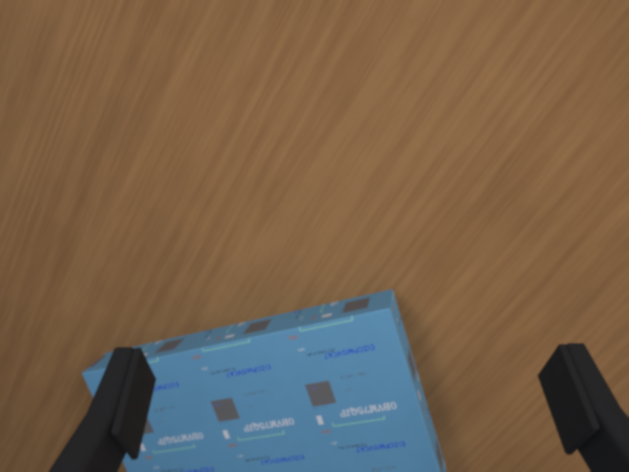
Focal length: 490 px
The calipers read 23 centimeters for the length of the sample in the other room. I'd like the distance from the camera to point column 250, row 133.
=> About 25.9 centimeters.
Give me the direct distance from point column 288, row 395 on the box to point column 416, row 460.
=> Estimated: 7.7 centimeters.
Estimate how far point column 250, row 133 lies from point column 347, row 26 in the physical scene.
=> ~7.3 centimeters
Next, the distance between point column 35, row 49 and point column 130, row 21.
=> Looks like 6.1 centimeters.
